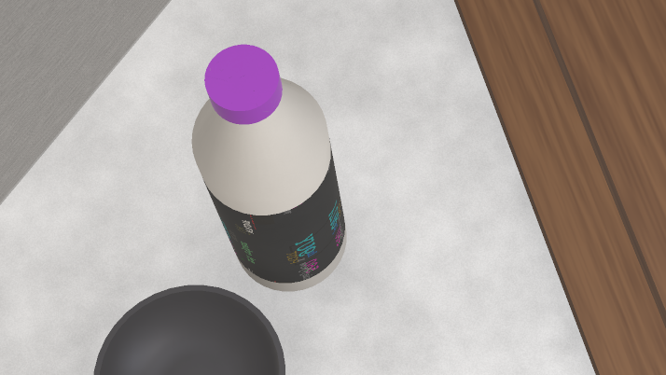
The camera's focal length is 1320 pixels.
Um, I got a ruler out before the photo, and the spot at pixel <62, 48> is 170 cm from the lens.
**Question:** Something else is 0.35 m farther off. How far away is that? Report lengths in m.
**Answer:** That comes to 2.05 m.

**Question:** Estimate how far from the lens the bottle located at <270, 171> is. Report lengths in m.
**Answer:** That's 0.626 m.

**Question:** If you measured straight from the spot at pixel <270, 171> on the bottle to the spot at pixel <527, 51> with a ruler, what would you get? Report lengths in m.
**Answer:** 0.25 m

